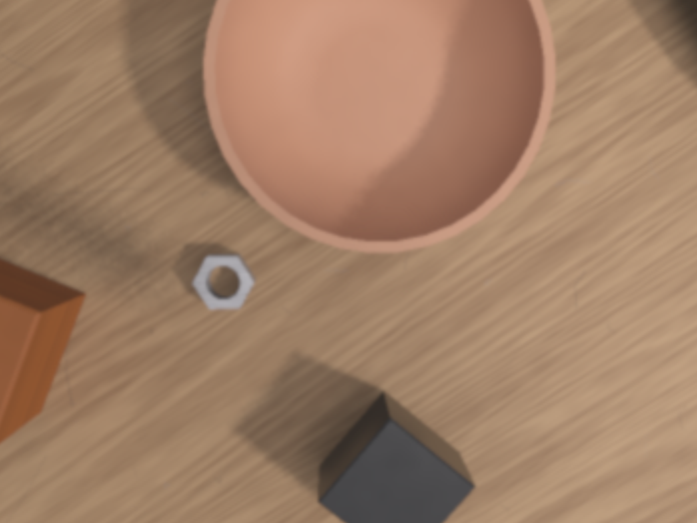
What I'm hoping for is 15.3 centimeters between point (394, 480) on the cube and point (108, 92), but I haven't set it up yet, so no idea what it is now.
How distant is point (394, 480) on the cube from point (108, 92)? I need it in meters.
0.145 m

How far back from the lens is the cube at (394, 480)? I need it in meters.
0.229 m

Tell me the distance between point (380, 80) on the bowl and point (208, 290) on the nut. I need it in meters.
0.082 m

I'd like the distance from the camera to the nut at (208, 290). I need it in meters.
0.249 m

